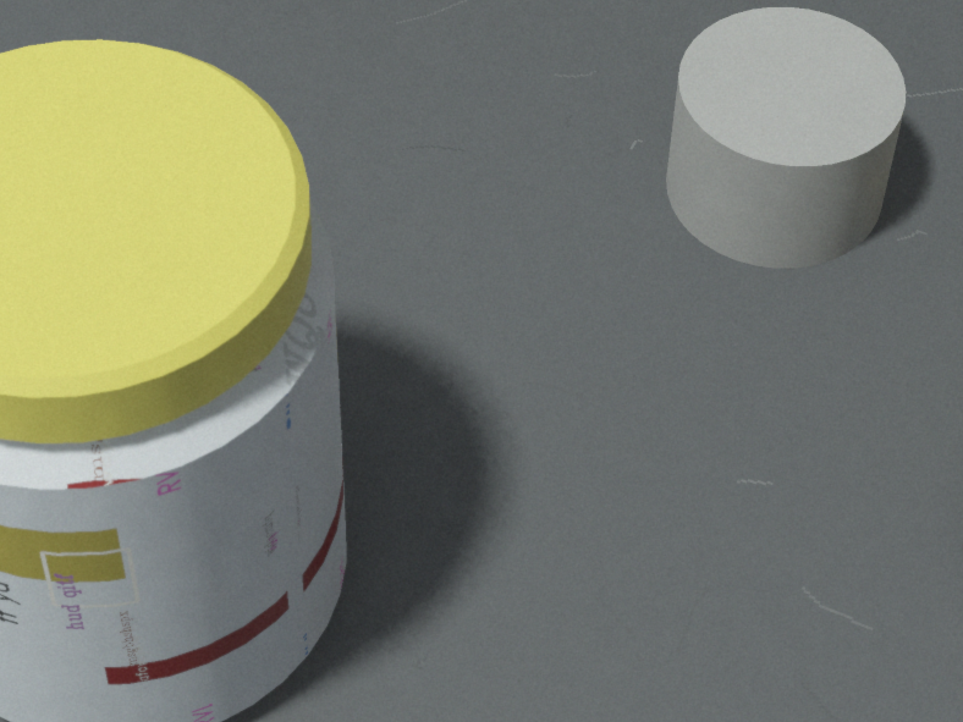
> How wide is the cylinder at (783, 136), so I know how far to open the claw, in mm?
44
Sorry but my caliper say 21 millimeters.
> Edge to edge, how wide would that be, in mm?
21
